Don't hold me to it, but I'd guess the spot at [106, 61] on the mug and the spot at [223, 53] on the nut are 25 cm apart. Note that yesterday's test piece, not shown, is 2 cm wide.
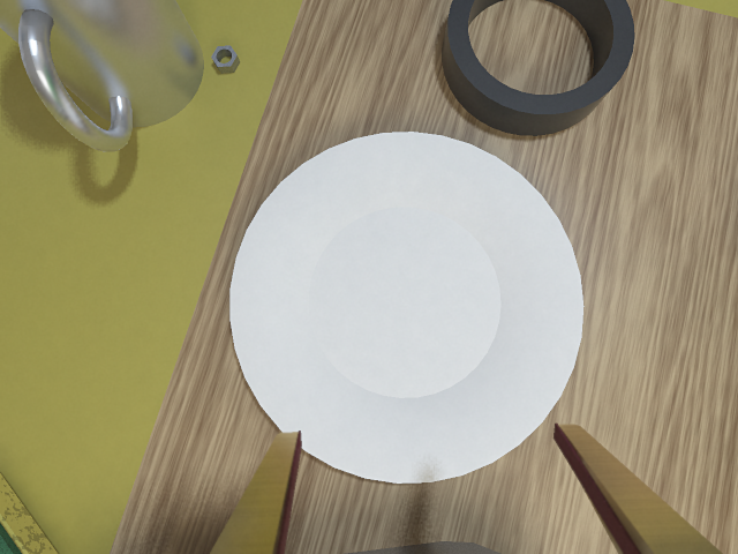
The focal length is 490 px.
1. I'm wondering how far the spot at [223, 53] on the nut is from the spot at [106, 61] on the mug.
They're about 8 cm apart.
